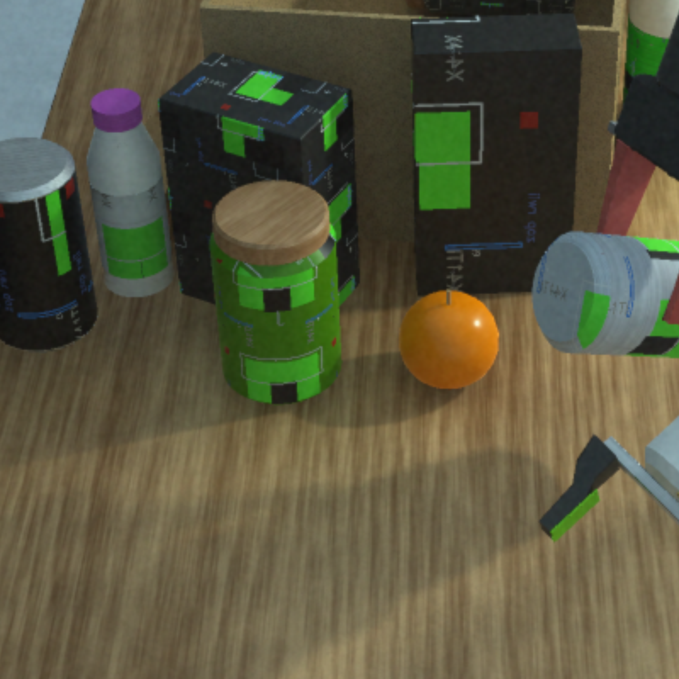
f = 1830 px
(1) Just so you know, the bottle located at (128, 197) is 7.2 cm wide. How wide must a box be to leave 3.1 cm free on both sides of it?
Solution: 13.4 cm
